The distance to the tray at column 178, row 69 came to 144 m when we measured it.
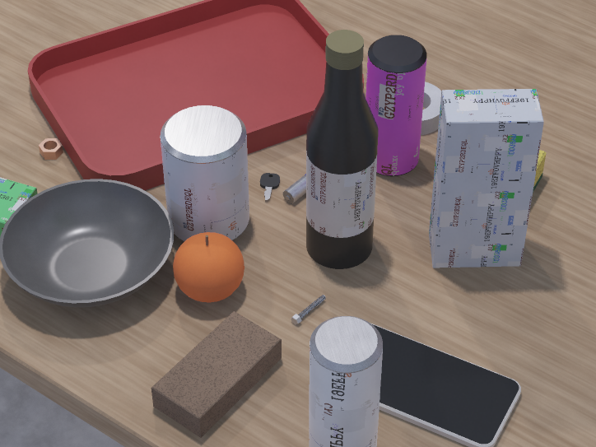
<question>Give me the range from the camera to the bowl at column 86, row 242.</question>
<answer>126.6 cm</answer>
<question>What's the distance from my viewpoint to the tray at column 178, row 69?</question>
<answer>That 144 m doesn't fit this picture. I'd estimate 144 cm.</answer>
